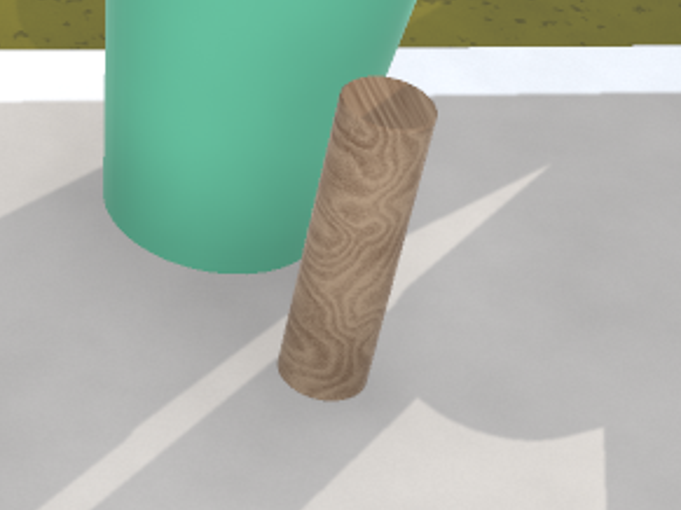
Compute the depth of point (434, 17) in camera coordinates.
roughly 26.7 in
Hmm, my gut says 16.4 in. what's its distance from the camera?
roughly 26.7 in
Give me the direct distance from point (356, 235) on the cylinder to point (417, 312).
roughly 2.6 in
